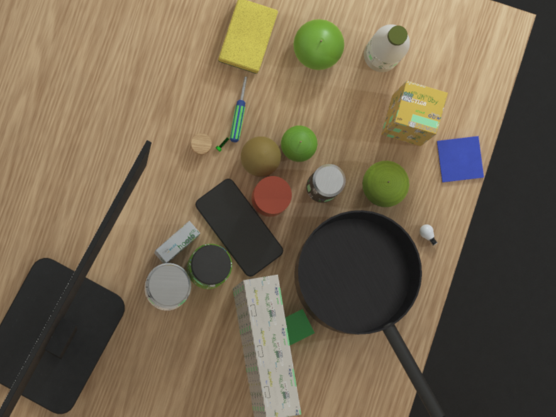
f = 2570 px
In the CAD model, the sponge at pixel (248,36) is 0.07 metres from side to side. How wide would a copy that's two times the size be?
0.14 metres.
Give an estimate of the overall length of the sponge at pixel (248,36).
Around 0.11 metres.
